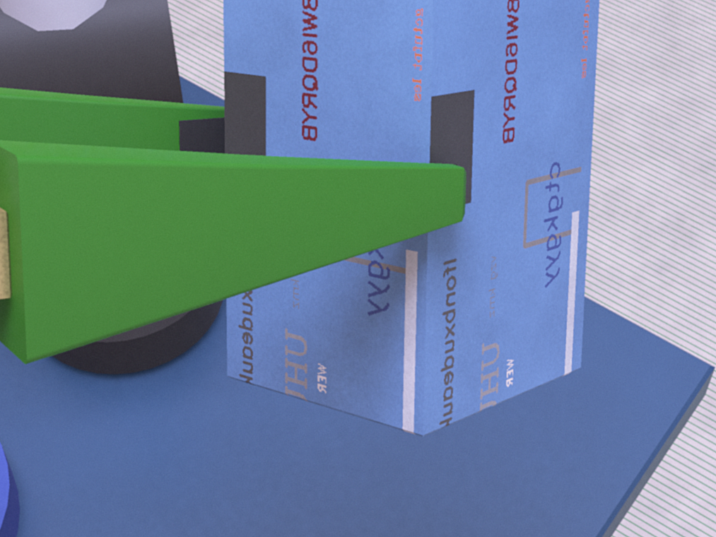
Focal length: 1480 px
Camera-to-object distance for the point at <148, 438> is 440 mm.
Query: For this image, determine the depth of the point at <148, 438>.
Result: 440 mm.
